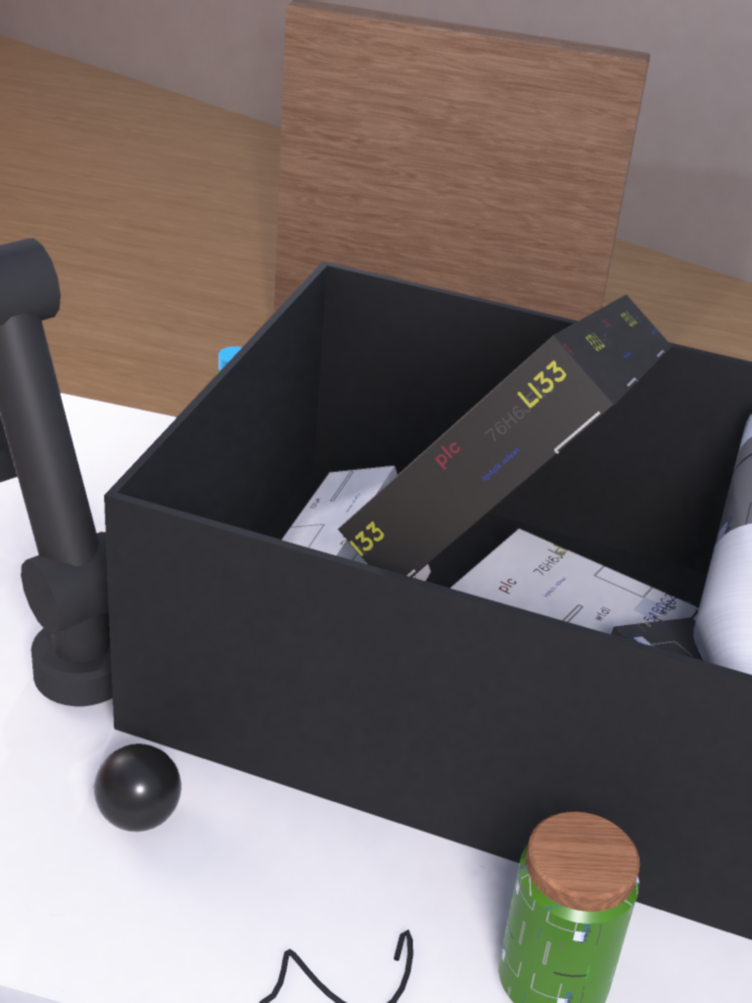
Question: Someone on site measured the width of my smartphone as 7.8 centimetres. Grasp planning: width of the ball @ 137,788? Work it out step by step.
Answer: Depth ≈ 96.9 cm
Endpoints: (94, 787), (180, 787)
Size in the image = 180 − 94 = 86 px
Focal length ≈ 1400 px
Physical size = depth × size in the image / focal length = 96.9 × 86 / 1400 = 6.0 cm
